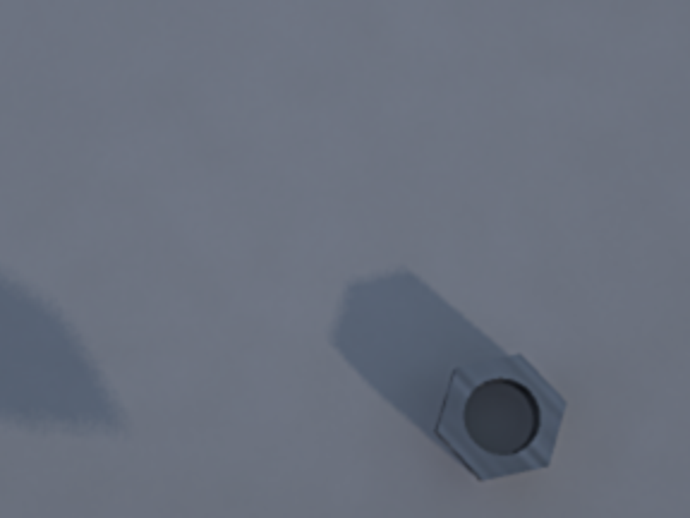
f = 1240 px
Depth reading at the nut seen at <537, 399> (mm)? Approximately 105 mm
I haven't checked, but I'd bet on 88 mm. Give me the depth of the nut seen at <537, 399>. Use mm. Approximately 105 mm
